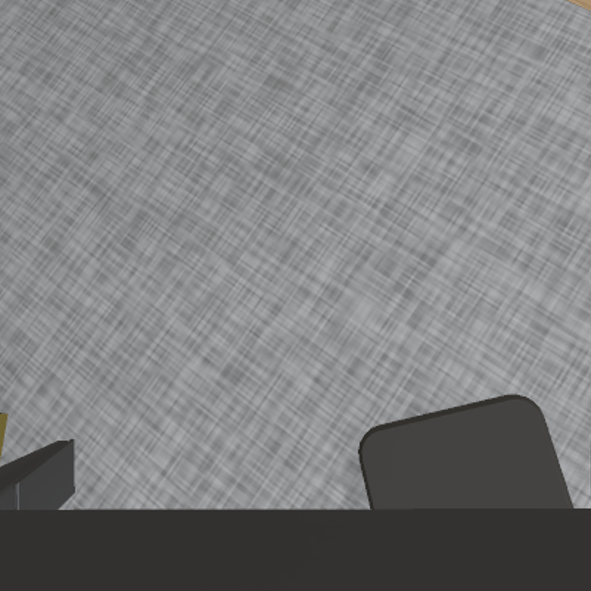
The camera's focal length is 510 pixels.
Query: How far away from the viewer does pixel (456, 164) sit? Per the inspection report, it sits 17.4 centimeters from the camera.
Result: 17.4 centimeters.
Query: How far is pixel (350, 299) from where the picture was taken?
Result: Around 17.6 centimeters.
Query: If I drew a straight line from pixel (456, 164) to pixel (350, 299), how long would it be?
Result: Around 6.1 centimeters.
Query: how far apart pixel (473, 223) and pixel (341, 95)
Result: Around 7 centimeters.
